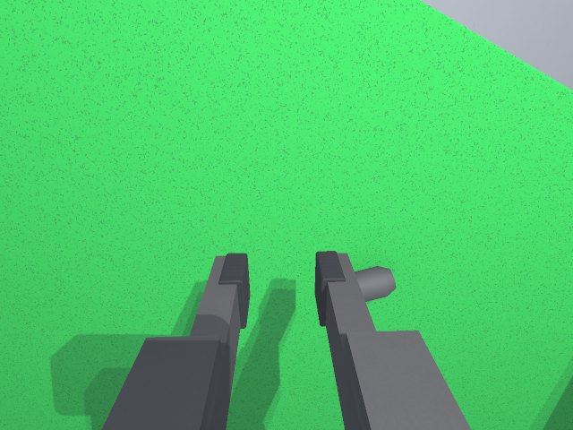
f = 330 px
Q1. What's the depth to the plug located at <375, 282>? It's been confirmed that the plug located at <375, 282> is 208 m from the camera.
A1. About 208 mm, going by the photo. Is 208 m a typo?

